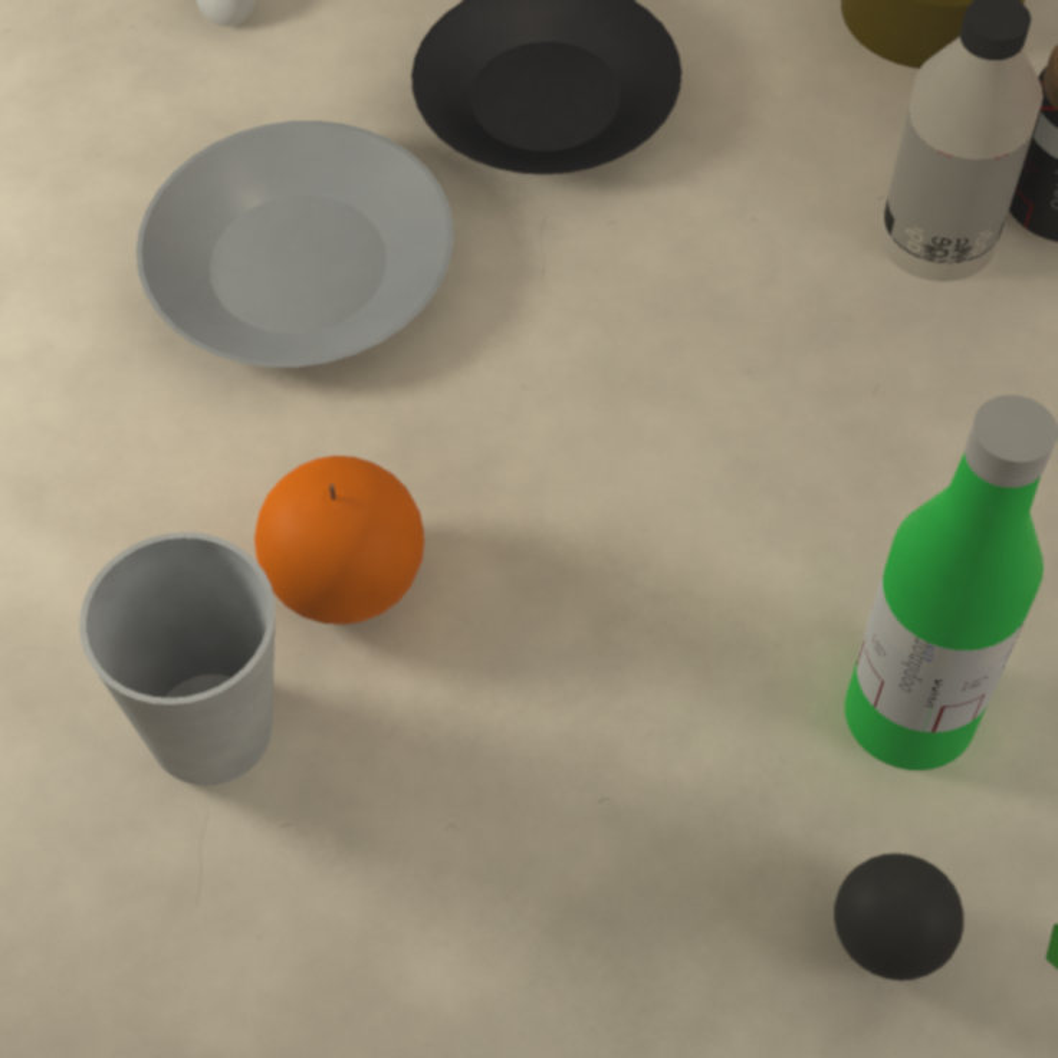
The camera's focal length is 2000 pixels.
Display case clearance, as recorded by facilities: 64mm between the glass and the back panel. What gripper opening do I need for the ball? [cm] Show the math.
Distance from the camera ≈ 83.9 cm
Edges: (840, 887), (957, 946)
Apparent size = √((957 - 840)² + (946 - 887)²) = 131 px
Actual size = distance from the camera · apparent size / focal length = 83.9 · 131 / 2000 = 5.5 cm
